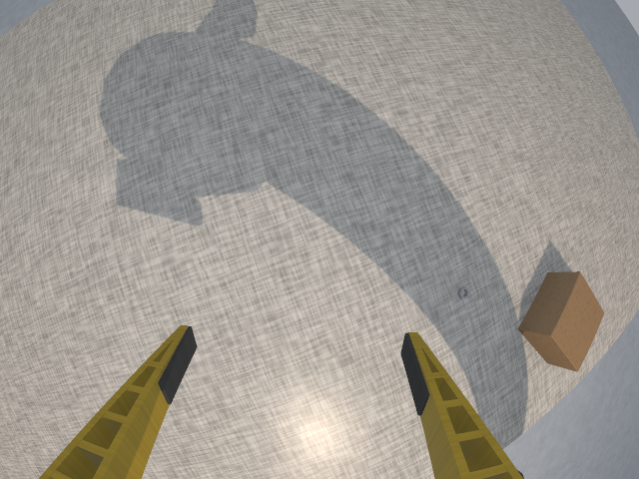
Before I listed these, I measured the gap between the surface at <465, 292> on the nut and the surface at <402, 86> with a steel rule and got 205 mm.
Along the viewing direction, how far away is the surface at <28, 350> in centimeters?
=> approx. 19.3 centimetres
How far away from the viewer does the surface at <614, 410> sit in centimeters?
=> approx. 97.7 centimetres
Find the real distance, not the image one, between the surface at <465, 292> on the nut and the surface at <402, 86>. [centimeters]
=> 20.5 centimetres
